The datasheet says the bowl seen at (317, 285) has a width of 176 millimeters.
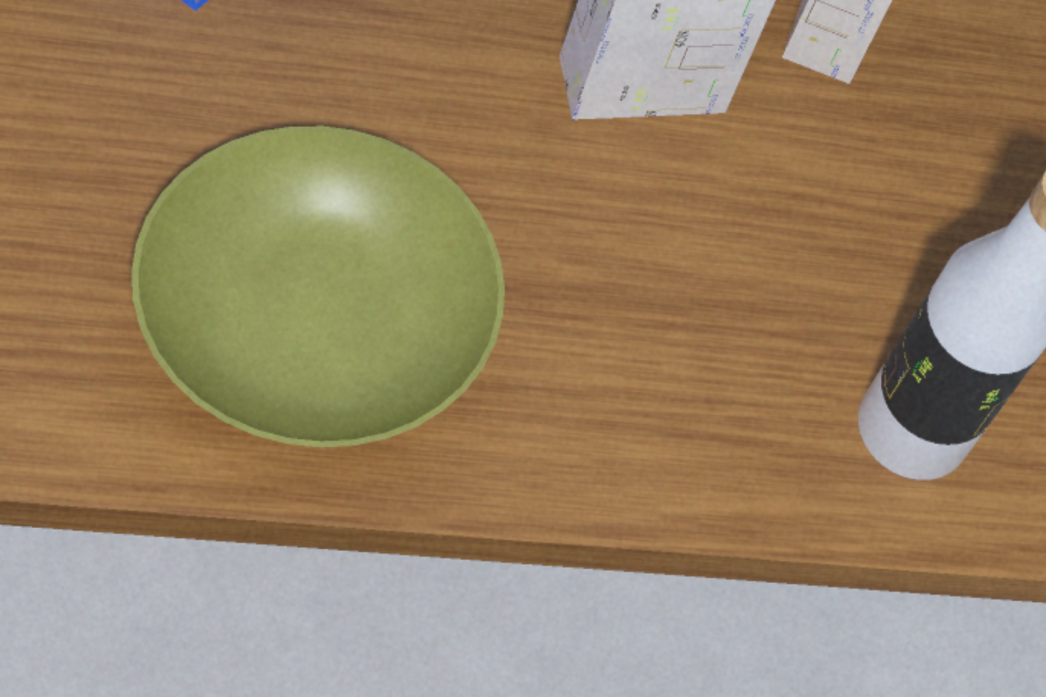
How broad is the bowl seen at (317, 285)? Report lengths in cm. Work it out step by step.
Actual span = 17.6 cm (as stated)
Answer: 17.6 cm
